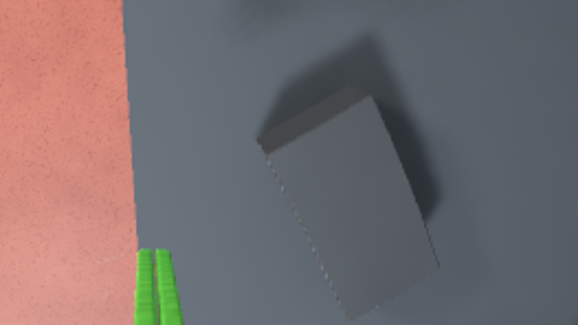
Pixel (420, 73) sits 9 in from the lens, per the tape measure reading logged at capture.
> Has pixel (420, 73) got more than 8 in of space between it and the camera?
Yes
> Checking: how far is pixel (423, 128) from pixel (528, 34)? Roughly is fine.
3 in
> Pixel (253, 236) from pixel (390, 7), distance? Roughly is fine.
5 in
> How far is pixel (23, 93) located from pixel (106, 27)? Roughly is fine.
2 in
